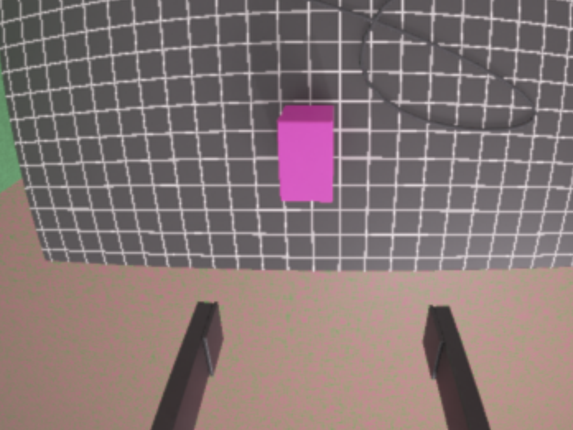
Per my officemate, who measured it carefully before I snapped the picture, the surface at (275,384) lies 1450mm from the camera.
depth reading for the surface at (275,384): 1450mm
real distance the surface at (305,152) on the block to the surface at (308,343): 1177mm
